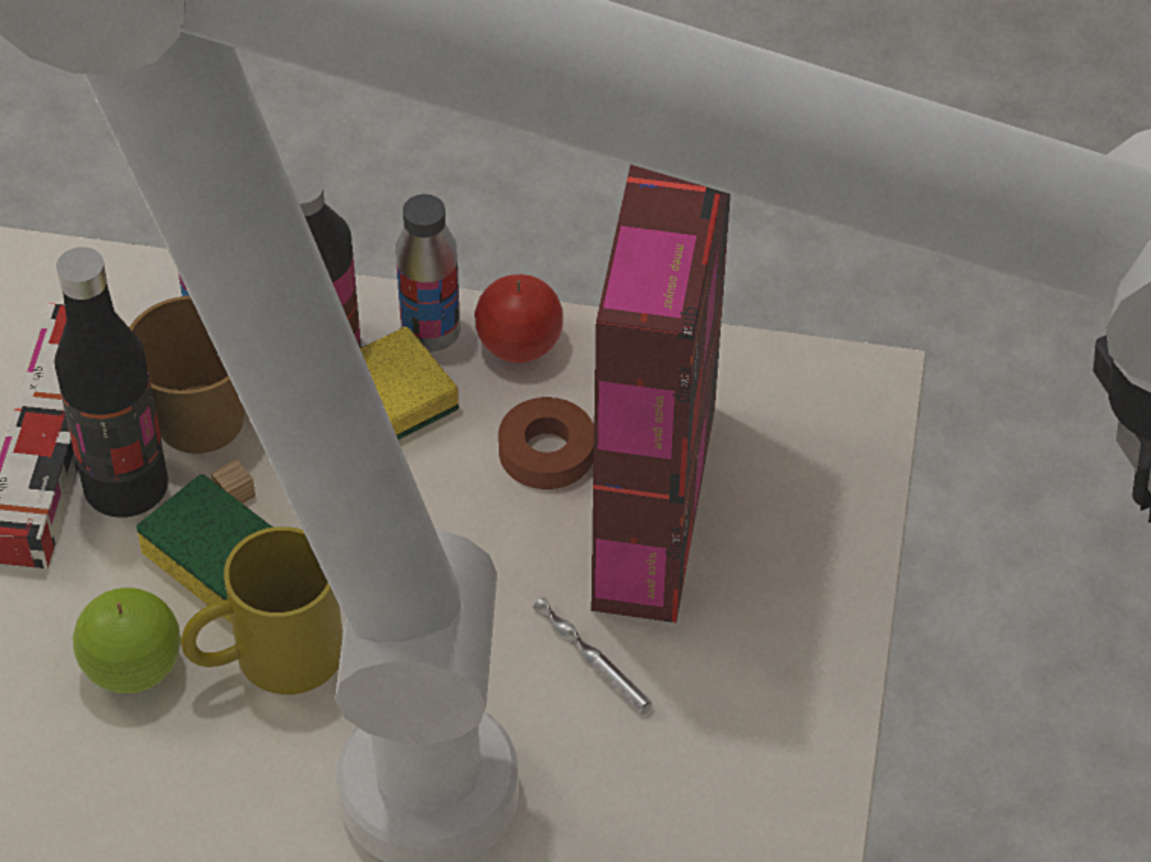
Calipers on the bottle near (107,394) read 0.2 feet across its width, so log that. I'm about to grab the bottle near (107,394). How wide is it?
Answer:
0.2 feet.
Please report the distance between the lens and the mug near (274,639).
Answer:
6.1 feet.
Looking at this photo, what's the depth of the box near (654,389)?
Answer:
5.8 feet.
